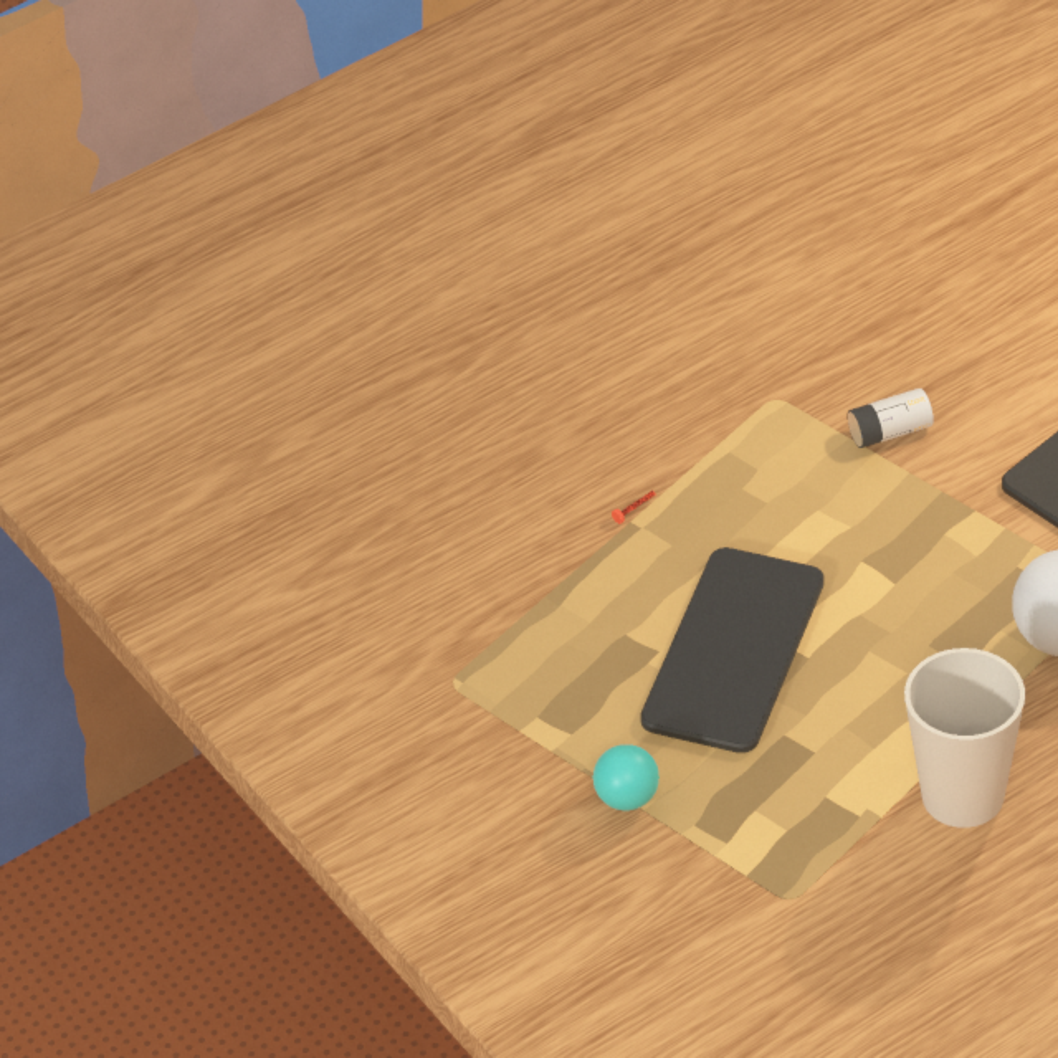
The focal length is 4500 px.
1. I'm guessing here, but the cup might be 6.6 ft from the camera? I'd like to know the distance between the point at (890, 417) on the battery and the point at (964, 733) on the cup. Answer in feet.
0.9 ft
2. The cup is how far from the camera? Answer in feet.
8.9 ft
